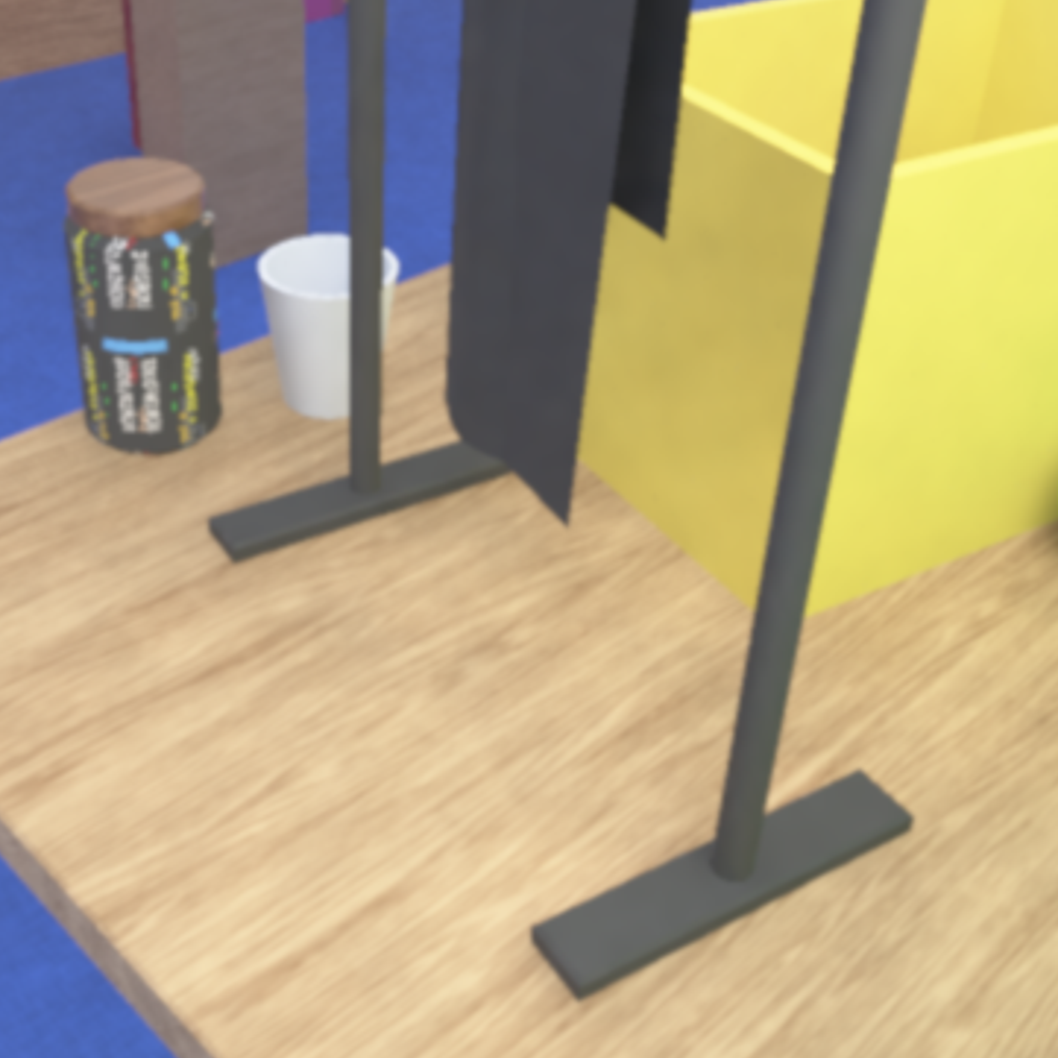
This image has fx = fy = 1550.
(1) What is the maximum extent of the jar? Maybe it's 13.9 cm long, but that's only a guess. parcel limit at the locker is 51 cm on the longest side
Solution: 15.3 cm
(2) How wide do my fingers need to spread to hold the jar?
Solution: 7 cm
